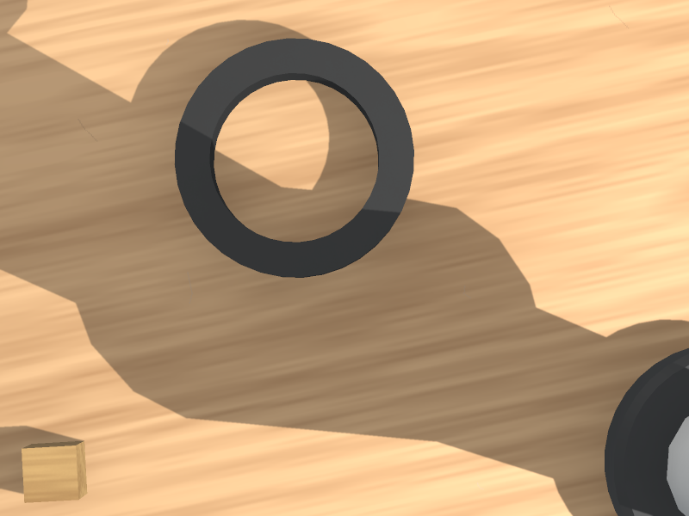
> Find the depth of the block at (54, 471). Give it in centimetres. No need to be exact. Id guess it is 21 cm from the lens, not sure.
75
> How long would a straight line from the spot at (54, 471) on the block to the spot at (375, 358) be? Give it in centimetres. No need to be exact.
15
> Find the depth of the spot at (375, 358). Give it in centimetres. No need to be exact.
77
